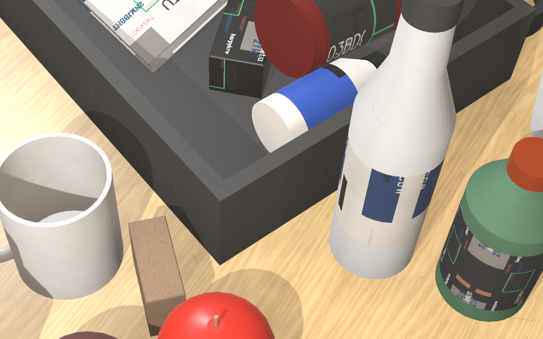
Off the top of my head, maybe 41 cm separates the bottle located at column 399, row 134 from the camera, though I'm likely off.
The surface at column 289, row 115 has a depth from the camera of 62.3 cm.
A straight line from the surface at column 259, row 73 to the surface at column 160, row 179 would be 12.2 cm long.
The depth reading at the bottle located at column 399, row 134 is 48.8 cm.
